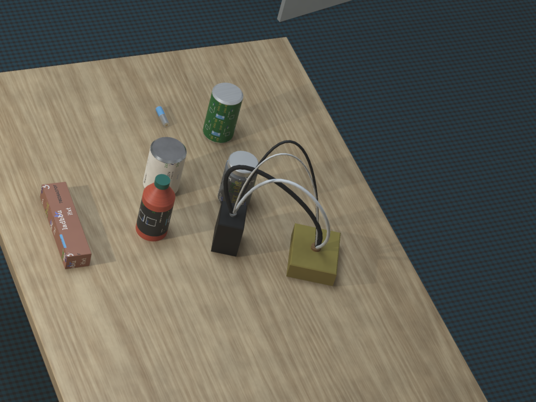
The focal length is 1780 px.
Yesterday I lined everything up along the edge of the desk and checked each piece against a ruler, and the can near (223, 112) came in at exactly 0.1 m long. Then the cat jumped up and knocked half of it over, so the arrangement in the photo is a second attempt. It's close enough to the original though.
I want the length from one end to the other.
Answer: 0.1 m
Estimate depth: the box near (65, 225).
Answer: 2.63 m
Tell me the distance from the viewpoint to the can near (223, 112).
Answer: 2.8 m
